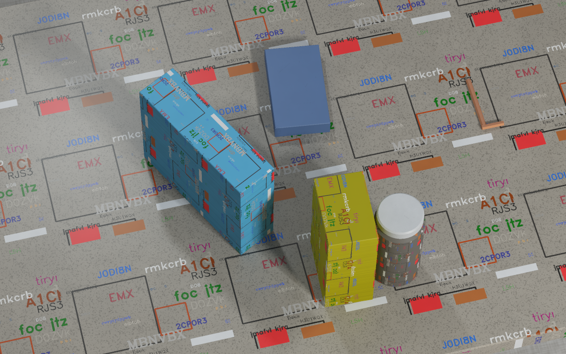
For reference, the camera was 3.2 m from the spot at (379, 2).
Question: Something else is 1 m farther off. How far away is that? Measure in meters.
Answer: 4.2 m

